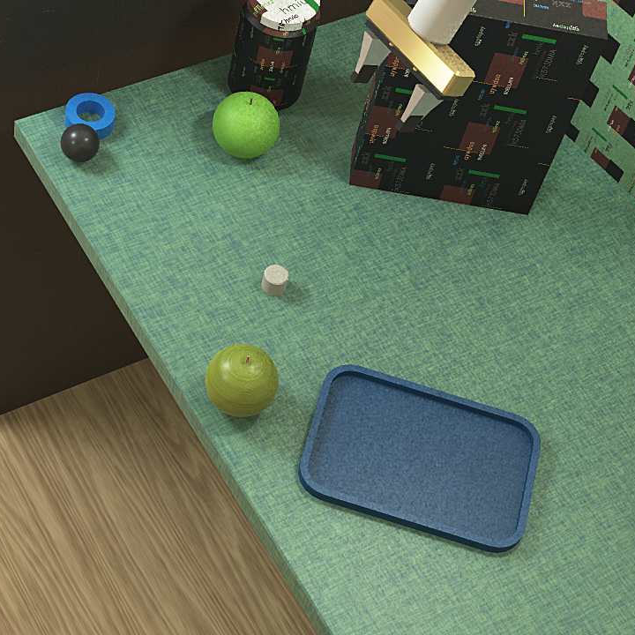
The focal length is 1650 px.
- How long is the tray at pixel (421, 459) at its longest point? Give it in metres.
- Along its longest axis, the tray at pixel (421, 459) measures 0.23 m.
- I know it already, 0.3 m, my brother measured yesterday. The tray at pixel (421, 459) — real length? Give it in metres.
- The longest visible dimension of the tray at pixel (421, 459) is 0.3 m.
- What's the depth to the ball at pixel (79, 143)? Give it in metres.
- Along the camera's viewing axis, the ball at pixel (79, 143) is 2.32 m out.
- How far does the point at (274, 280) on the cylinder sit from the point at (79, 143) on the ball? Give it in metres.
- The Euclidean distance from the point at (79, 143) on the ball to the point at (274, 280) on the cylinder measures 0.34 m.
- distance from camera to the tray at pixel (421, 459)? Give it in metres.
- In camera coordinates, the tray at pixel (421, 459) has a depth of 2.16 m.
